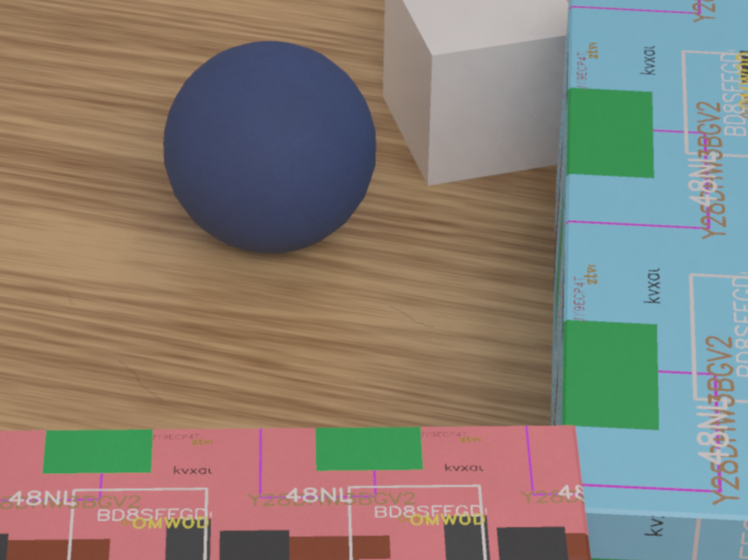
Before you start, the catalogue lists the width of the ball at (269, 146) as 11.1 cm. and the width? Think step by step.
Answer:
Real span ≈ 11.1 cm (from the question)
No estimate is needed, so the answer is 11.1 cm.
